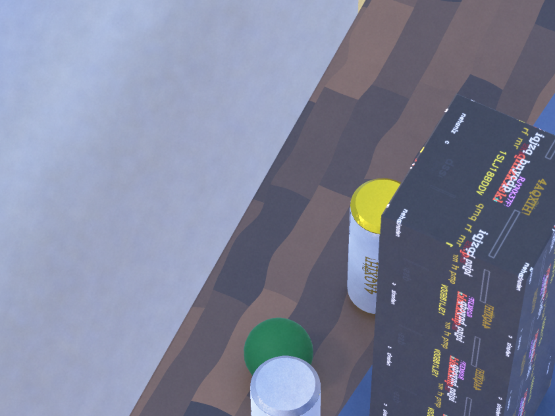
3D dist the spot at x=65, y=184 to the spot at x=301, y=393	20.2 inches
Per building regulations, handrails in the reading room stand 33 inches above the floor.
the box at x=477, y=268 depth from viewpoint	34.6 inches
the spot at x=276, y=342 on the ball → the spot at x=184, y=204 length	28.6 inches
